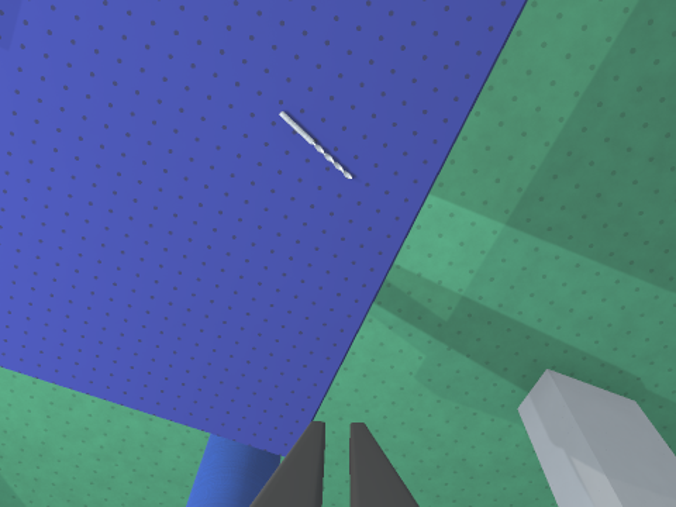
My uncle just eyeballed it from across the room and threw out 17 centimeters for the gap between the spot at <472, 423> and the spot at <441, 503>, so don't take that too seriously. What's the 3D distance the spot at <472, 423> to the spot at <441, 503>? A string stretched from the spot at <472, 423> to the spot at <441, 503> would measure 33 centimeters.
